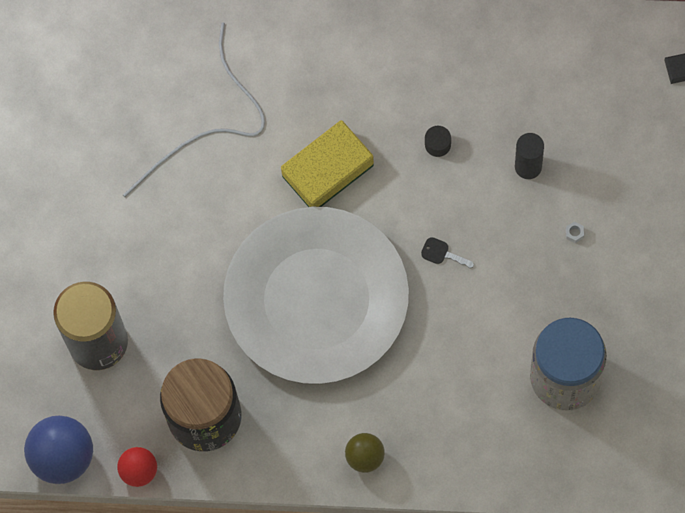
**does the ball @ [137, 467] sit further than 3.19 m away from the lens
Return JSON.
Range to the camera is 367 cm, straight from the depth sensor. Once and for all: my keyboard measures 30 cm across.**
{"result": true}

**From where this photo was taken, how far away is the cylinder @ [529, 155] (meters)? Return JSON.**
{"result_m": 3.76}

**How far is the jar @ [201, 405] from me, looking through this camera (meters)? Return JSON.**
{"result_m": 3.61}

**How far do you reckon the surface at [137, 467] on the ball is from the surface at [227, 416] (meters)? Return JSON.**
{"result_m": 0.15}

